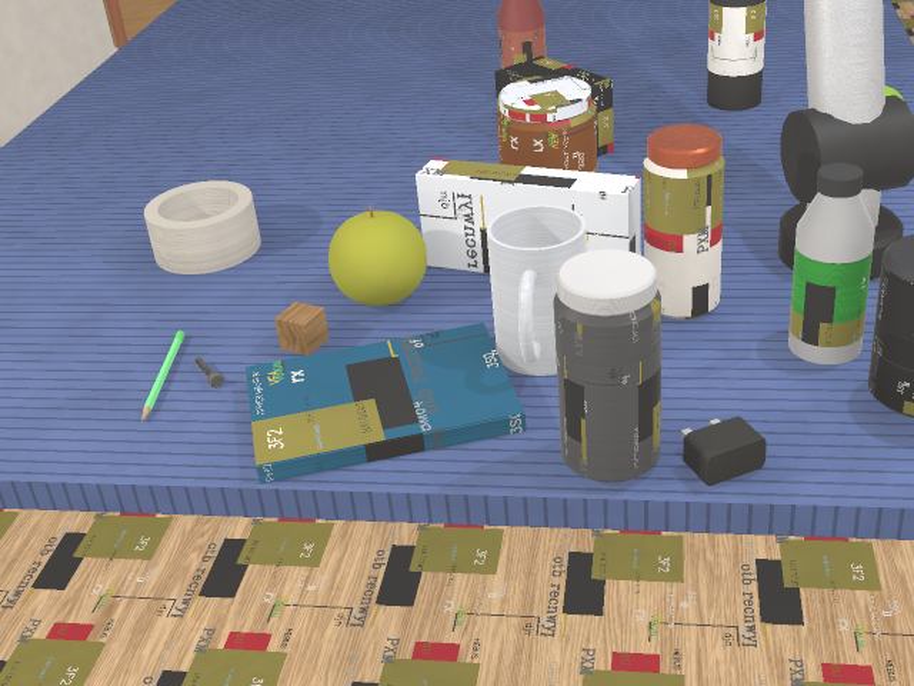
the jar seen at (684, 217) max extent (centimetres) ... 15.2
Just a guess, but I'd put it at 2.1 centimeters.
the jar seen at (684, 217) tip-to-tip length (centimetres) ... 15.2
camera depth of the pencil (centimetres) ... 92.8
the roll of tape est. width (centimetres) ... 9.8
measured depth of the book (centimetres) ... 85.2
